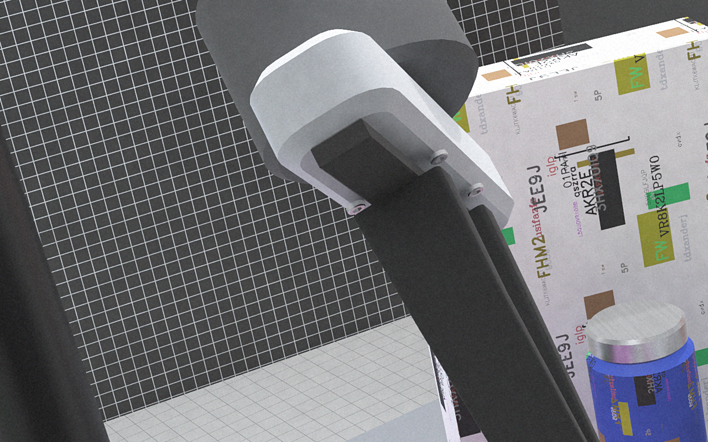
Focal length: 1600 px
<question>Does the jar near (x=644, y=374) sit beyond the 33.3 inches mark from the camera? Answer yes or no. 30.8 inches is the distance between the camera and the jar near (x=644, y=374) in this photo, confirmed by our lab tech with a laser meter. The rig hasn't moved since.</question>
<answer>no</answer>
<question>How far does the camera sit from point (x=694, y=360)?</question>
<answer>~31.4 inches</answer>
